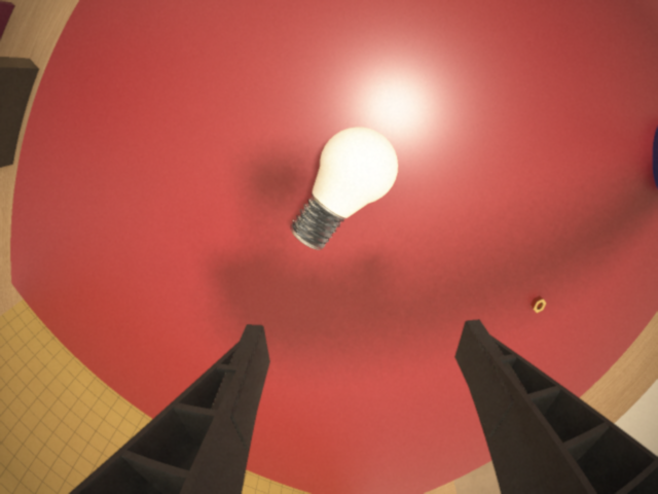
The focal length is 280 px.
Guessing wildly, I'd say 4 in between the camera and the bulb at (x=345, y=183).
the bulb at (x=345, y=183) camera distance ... 6 in.
